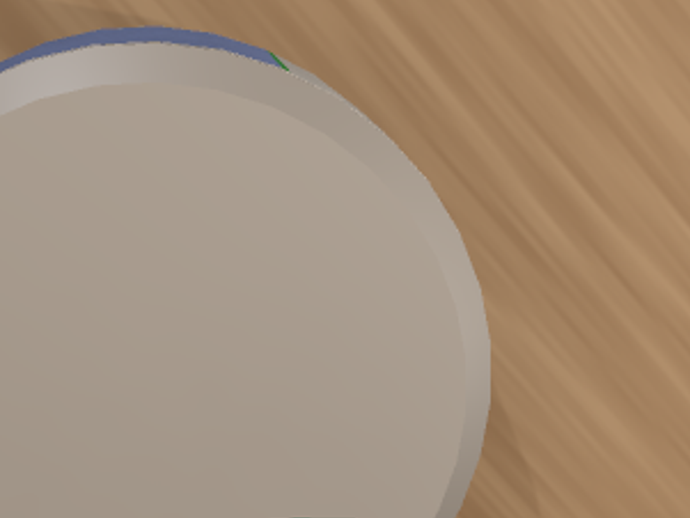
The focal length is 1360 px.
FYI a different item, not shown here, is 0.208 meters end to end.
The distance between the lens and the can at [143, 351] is 0.159 meters.
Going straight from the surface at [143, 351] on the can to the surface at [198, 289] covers 0.01 meters.
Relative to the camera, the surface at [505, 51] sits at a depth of 0.192 meters.
